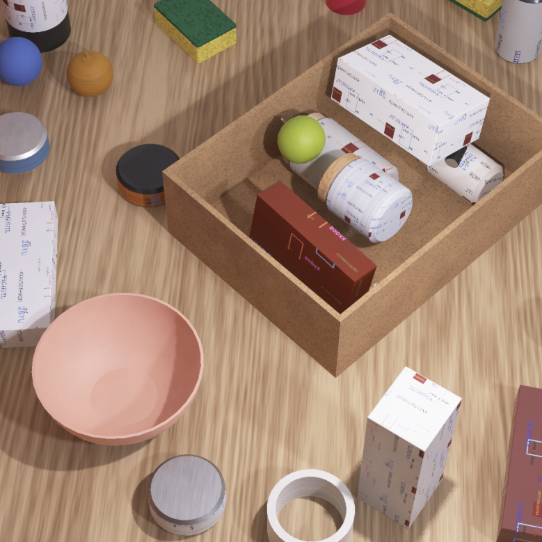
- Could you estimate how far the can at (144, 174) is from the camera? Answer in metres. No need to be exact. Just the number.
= 1.7
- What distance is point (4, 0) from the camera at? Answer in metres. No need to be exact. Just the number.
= 1.8
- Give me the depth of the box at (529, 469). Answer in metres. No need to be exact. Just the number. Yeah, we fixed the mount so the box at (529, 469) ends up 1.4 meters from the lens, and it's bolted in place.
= 1.4
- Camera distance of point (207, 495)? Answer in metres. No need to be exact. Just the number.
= 1.4
